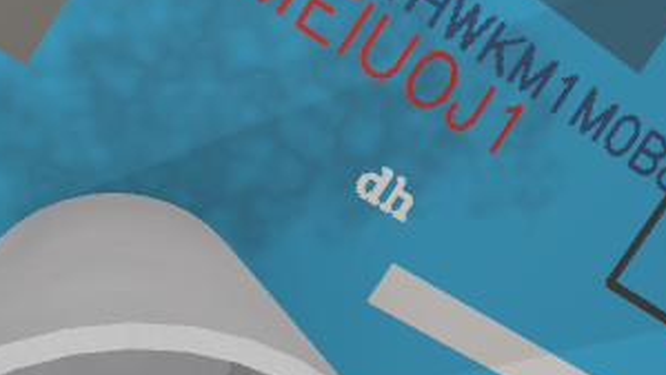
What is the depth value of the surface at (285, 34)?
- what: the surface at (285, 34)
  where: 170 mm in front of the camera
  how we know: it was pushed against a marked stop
170 mm
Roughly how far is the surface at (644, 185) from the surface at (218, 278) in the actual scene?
93 mm
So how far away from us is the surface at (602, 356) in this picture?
199 mm
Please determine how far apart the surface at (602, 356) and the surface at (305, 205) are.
65 mm
